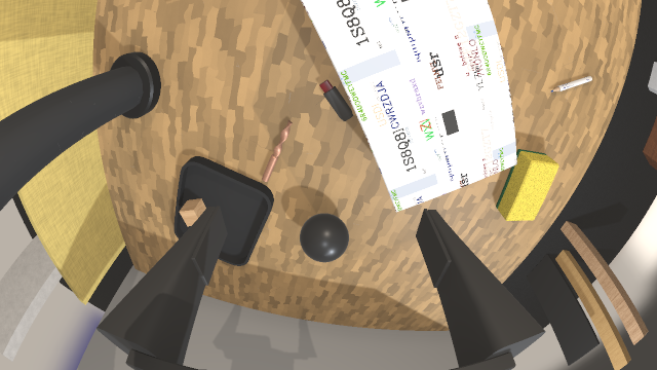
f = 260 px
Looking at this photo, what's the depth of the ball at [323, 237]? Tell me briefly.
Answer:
Around 30.7 cm.
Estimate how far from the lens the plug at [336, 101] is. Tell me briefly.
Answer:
26.5 cm, roughly.
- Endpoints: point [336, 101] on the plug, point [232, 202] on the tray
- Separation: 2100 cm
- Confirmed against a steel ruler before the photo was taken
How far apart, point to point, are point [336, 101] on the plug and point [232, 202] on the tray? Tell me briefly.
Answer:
It looks closer to 20.7 cm, so I'd double-check that 2100 cm.
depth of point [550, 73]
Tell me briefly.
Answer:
Depth: 23 cm.
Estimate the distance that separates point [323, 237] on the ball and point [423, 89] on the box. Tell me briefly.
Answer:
Just about 20.5 cm.
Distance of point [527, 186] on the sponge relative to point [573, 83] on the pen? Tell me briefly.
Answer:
Straight line: 17.4 cm.
